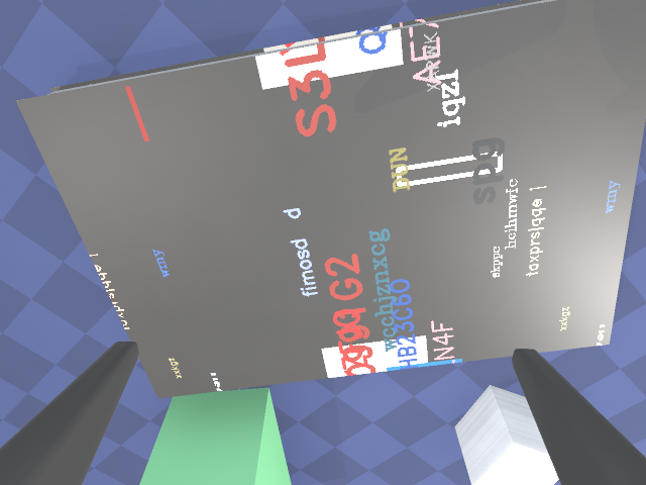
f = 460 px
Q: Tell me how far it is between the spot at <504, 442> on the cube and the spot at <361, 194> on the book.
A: Straight line: 16.2 cm.
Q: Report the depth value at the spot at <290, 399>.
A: Somewhere near 28.6 cm.
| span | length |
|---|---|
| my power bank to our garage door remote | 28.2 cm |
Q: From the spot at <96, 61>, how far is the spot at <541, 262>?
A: Close to 21 cm.
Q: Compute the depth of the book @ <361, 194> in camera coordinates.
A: It's about 19.2 cm away.
